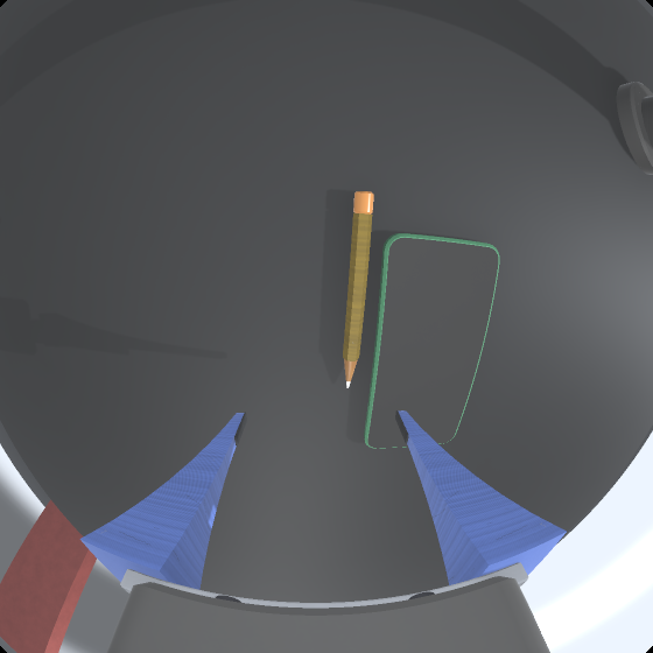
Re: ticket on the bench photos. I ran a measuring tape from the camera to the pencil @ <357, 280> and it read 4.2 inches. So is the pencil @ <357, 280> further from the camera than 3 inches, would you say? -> yep
